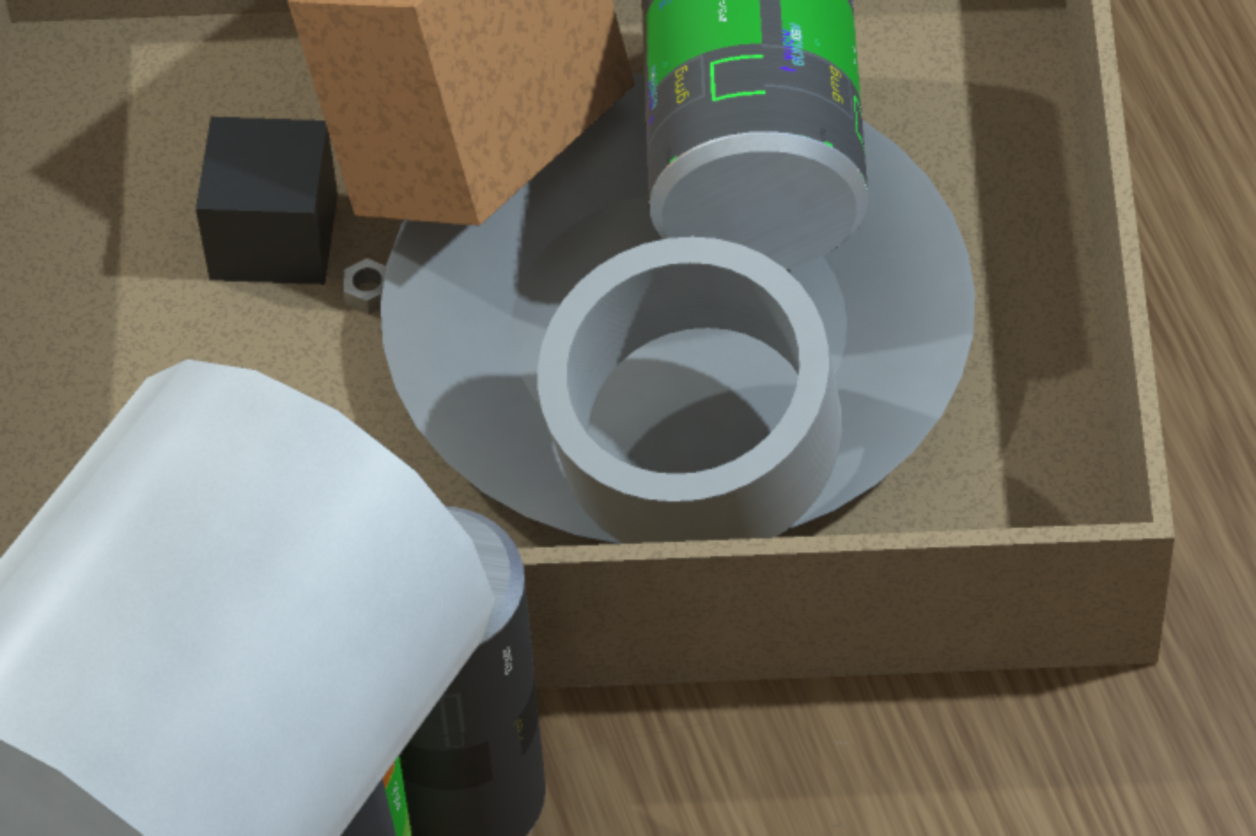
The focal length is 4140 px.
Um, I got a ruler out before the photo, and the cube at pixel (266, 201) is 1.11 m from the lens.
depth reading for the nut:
1.13 m
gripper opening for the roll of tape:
0.07 m
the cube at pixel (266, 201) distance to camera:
1.11 m
